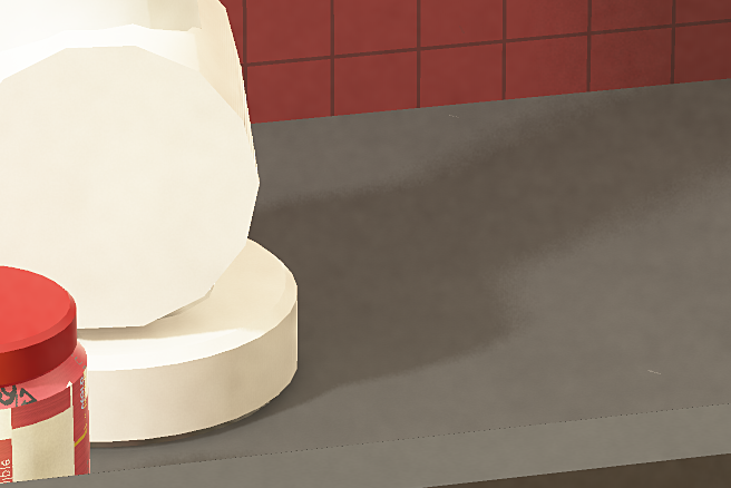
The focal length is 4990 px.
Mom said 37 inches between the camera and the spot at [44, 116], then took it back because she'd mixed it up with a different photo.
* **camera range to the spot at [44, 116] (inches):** 67
